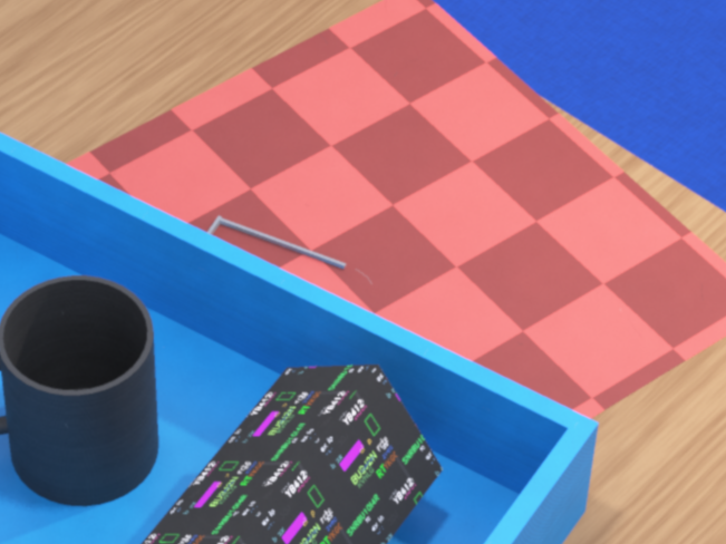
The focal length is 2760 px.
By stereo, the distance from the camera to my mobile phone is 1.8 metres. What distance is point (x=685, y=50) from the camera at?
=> About 2.9 metres.
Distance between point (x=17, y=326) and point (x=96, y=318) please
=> About 0.05 metres.
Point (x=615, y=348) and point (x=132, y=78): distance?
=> About 0.34 metres.
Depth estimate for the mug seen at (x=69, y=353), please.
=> About 1.46 metres.
